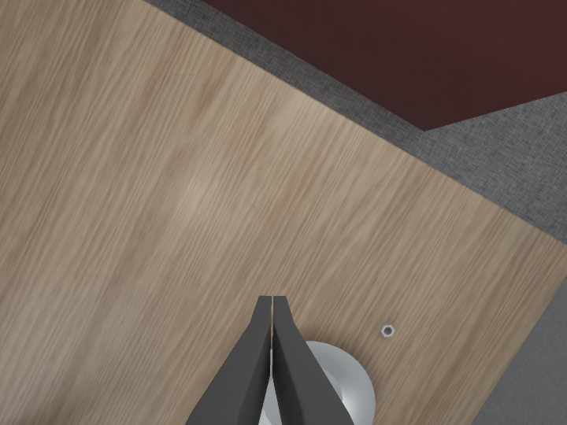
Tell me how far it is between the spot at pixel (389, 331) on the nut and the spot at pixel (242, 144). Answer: ~0.305 metres.
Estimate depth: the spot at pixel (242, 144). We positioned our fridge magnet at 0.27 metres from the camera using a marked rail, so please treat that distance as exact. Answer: ~0.362 metres.
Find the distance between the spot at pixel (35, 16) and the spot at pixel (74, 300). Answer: ~0.33 metres.
